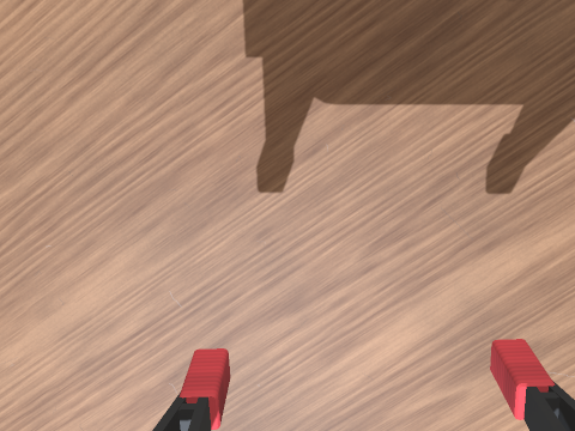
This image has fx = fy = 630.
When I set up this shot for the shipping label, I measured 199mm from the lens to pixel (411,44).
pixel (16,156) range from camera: 219mm
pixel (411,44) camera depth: 199mm
